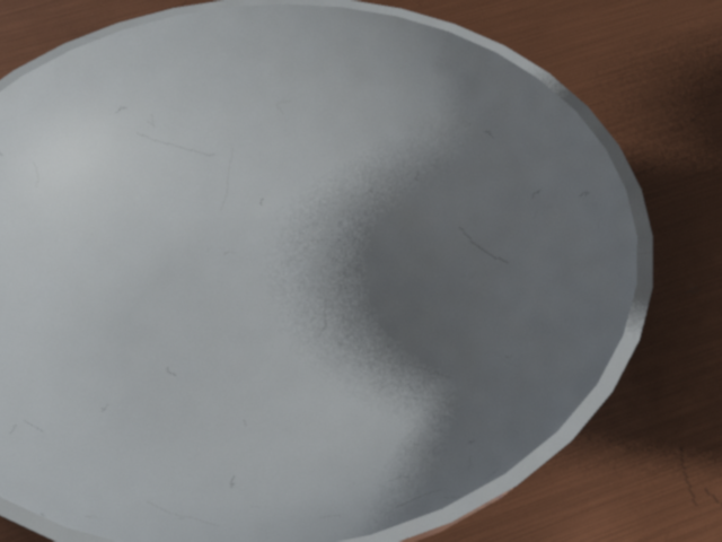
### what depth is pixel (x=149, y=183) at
0.344 m

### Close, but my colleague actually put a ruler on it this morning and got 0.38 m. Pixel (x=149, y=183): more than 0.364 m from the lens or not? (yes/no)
yes

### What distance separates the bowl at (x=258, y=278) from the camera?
0.365 m

